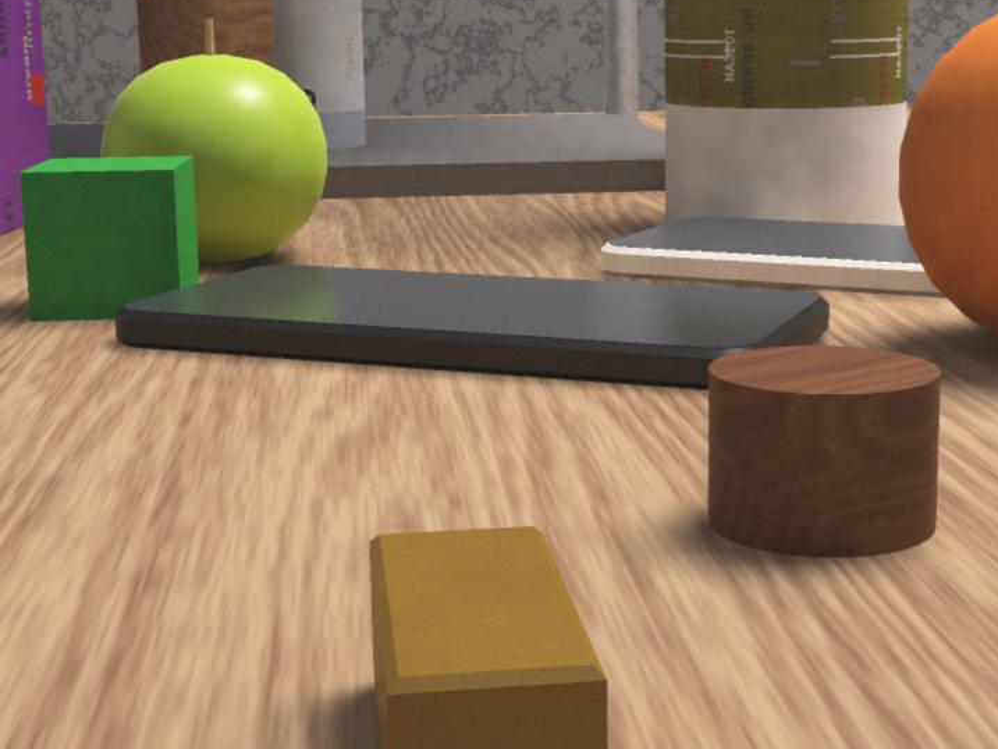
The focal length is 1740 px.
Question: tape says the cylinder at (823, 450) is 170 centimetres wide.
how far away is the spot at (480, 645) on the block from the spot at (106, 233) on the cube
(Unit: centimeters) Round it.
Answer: 28 centimetres

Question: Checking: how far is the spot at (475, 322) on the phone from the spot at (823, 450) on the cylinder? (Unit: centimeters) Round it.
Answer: 14 centimetres

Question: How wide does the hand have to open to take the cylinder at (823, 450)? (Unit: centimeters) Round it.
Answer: Roughly 3 centimetres. The 170 centimetres figure must have the wrong number or unit.

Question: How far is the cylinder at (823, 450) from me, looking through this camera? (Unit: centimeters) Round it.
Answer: 23 centimetres

